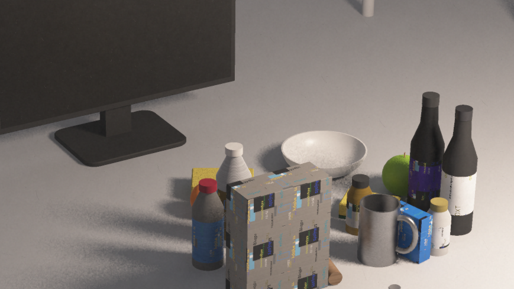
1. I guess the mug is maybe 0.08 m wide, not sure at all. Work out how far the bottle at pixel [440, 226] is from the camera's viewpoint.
2.79 m
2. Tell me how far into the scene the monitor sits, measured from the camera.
3.1 m
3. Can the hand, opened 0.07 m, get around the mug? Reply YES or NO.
NO
